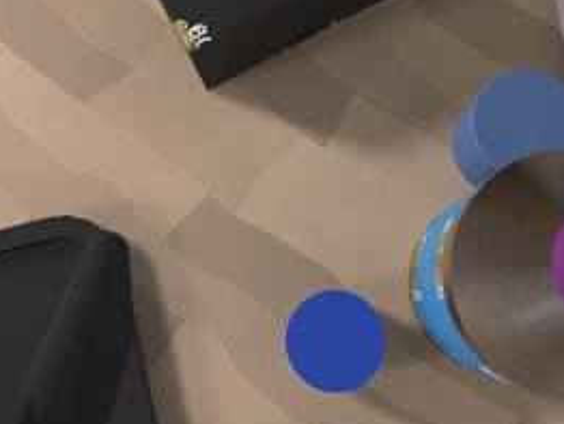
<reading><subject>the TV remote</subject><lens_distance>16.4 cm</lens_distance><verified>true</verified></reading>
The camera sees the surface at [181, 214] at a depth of 34.2 cm.
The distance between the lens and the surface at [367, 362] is 28.8 cm.
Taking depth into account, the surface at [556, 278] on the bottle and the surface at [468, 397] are 14.4 cm apart.
